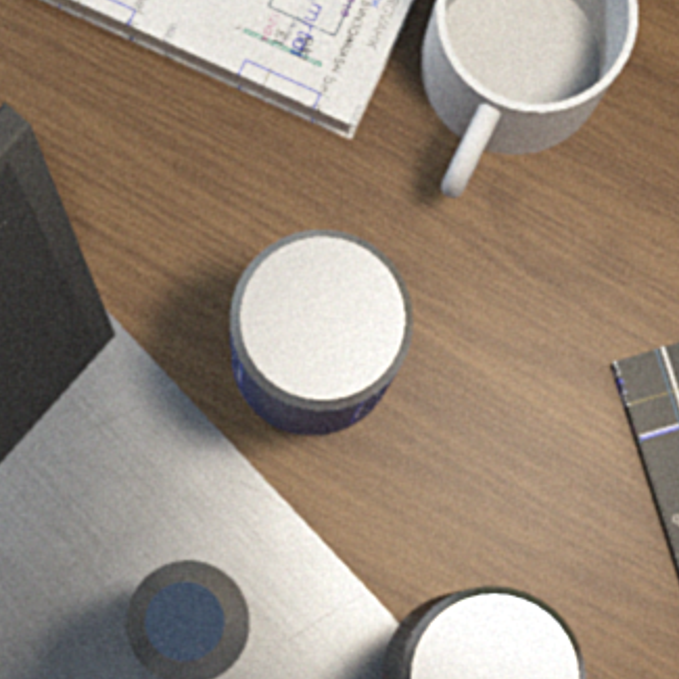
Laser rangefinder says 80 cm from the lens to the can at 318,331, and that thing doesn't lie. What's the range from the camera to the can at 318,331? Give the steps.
Distance from the camera = 80.0 cm (as stated)
Answer: 80.0 cm
